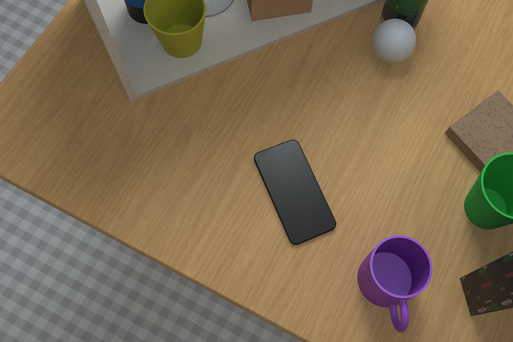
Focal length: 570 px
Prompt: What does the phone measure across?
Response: approx. 7 cm

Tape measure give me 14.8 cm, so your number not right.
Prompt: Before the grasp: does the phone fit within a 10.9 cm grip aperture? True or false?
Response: false

